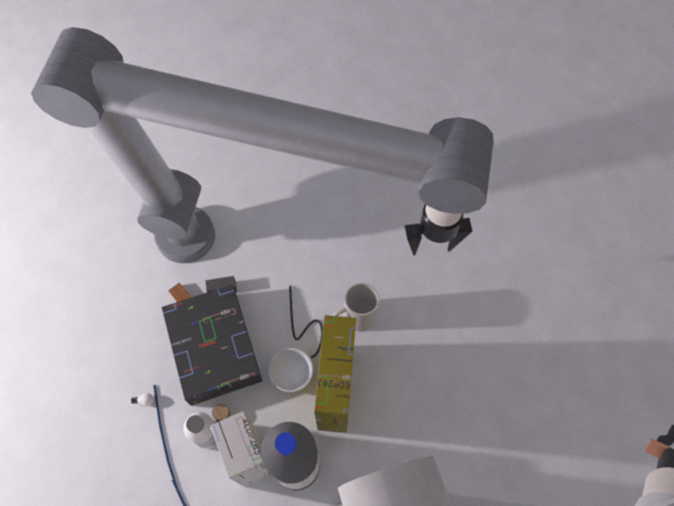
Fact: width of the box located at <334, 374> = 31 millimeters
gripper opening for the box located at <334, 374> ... 31 millimeters.
